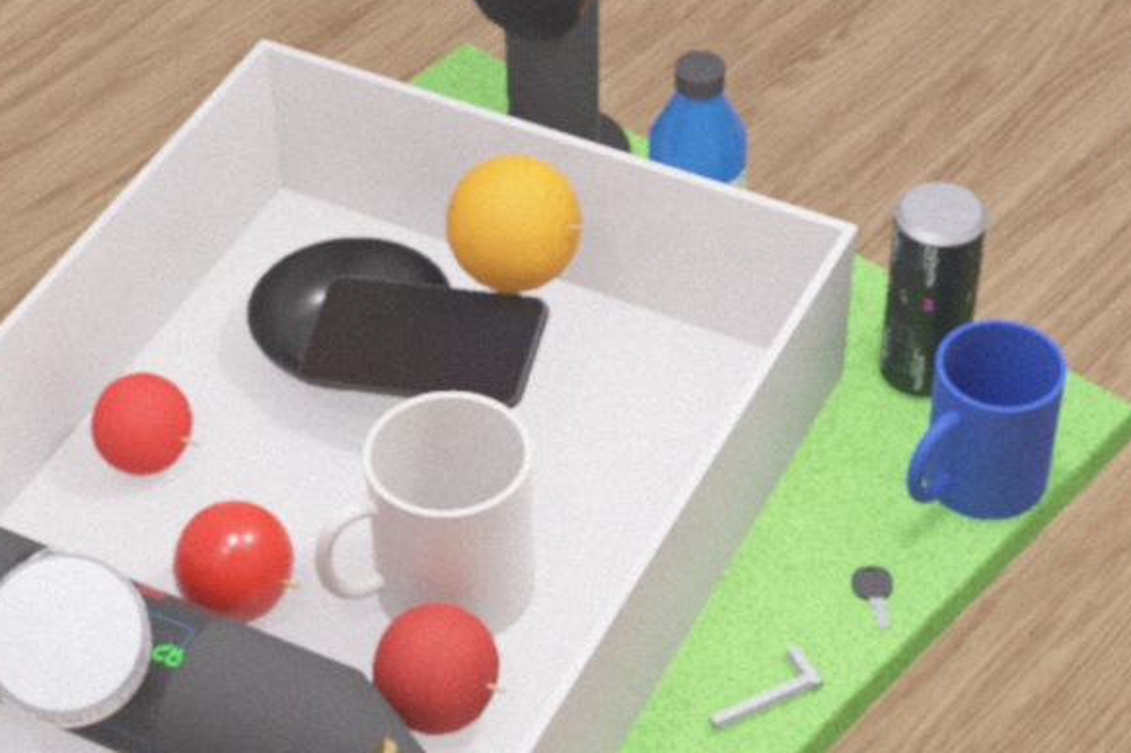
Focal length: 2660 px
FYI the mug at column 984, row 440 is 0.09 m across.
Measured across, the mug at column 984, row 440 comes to 0.09 m.
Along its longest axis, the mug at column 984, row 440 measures 0.14 m.
